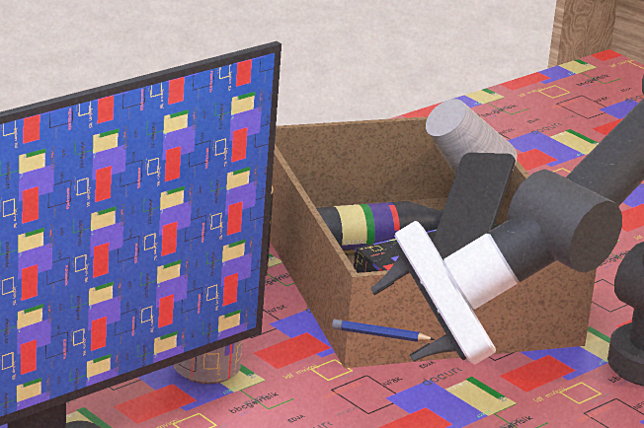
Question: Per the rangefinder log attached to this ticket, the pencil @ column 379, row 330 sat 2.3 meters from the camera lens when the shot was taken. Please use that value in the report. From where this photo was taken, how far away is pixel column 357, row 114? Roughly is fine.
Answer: The depth is 5.4 meters.

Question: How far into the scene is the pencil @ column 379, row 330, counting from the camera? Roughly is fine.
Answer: It's 2.3 meters.

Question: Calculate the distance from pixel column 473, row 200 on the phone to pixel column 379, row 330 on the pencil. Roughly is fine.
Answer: Straight line: 0.5 meters.

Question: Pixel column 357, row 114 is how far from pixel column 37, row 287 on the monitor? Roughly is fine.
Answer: Straight line: 3.2 meters.

